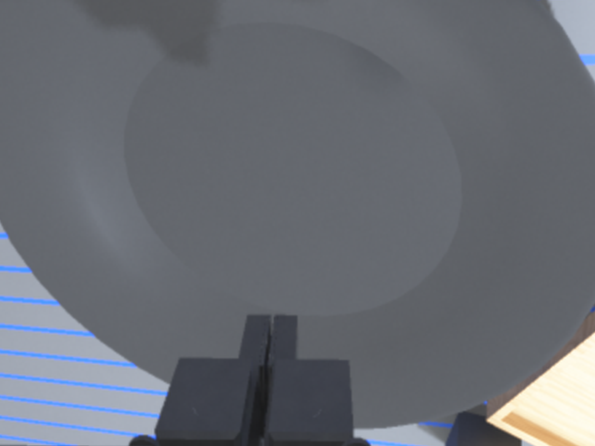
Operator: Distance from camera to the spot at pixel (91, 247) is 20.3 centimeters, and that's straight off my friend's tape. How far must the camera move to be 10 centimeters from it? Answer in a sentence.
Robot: That comes to 10.3 centimeters.
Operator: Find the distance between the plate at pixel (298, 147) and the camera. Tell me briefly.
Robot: 17.2 centimeters.
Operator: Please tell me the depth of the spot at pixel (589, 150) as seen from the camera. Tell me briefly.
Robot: 13.8 centimeters.
